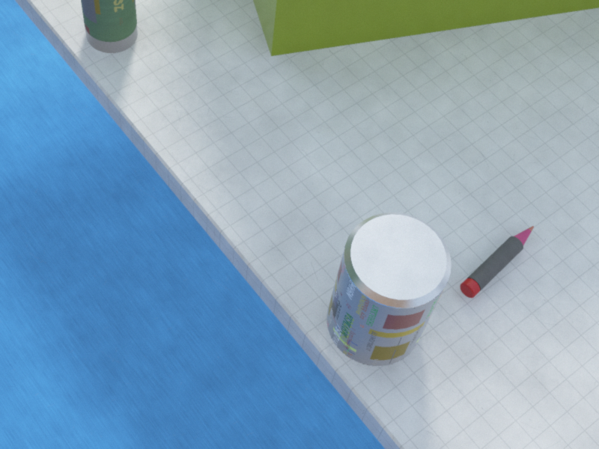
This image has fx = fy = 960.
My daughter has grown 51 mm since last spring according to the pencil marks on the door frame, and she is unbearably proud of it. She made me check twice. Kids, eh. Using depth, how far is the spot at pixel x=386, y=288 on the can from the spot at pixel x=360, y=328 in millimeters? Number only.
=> 53
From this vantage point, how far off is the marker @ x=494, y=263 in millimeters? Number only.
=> 770
